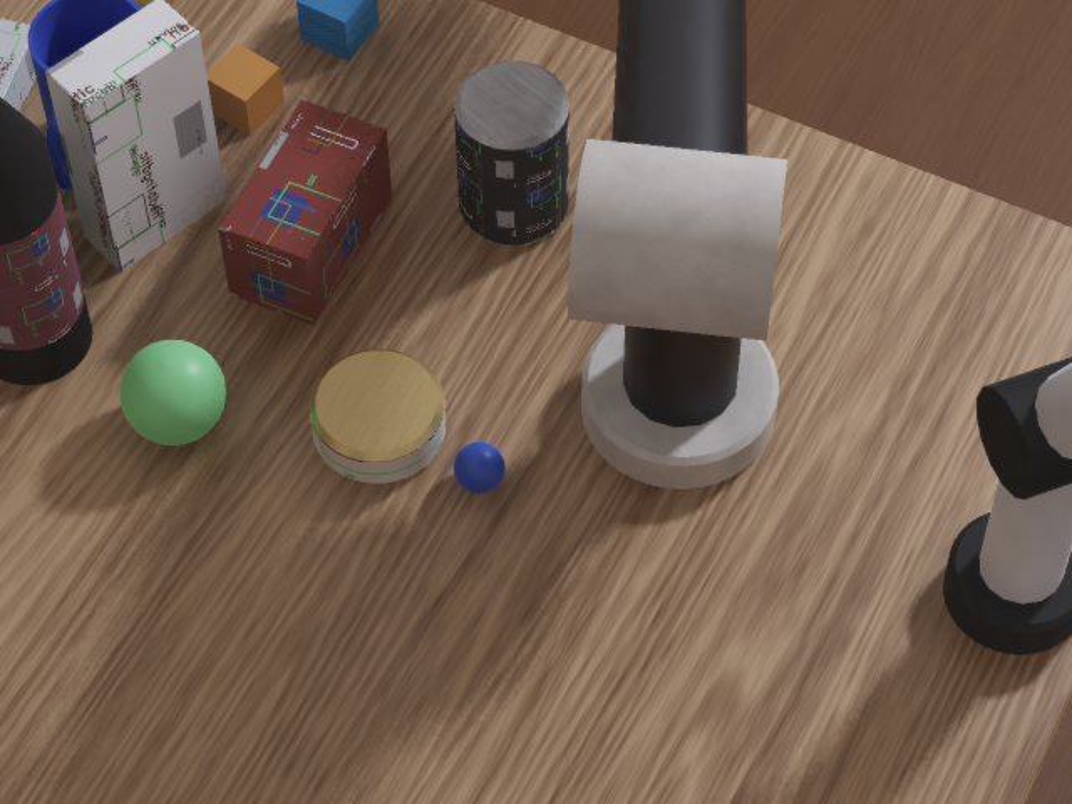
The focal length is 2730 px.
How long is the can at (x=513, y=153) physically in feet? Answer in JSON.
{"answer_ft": 0.4}
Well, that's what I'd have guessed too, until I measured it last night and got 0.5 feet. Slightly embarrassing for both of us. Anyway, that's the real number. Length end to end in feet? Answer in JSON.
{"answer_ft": 0.5}
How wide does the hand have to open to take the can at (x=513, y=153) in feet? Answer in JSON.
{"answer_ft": 0.3}
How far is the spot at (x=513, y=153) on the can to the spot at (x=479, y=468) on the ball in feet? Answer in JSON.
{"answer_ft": 0.8}
